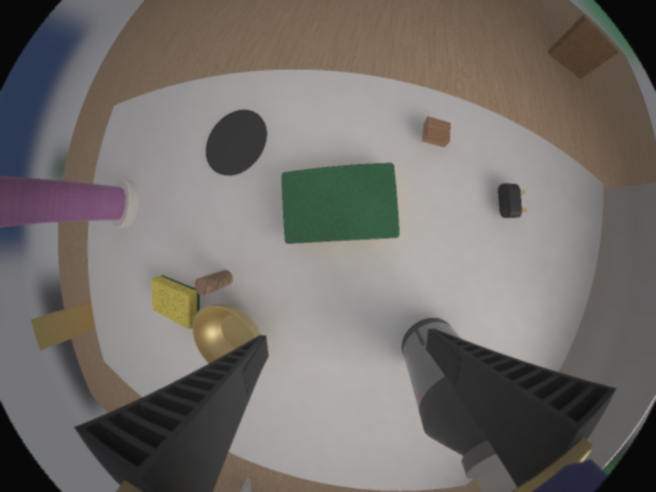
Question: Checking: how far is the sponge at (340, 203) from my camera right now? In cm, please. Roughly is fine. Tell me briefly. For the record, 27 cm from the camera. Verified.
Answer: It's 27 cm away.

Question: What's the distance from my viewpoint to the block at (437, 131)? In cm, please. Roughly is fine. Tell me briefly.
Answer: 25 cm from the camera.

